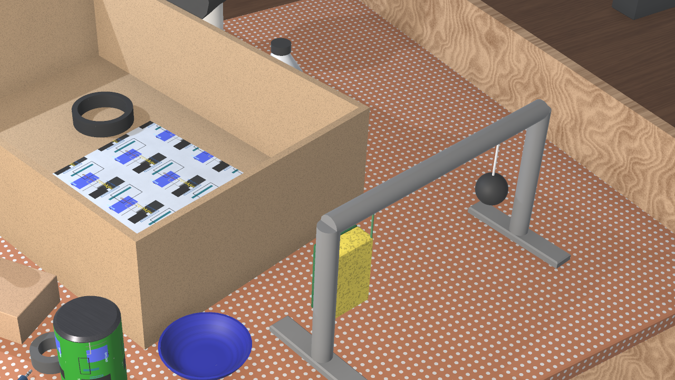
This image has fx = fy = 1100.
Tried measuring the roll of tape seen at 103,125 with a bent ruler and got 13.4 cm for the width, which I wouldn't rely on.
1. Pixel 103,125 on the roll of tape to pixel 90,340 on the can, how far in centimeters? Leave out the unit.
54.8
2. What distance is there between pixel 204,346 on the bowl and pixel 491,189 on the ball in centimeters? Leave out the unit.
41
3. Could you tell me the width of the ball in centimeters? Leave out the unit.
4.1
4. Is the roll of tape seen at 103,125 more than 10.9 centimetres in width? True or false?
False
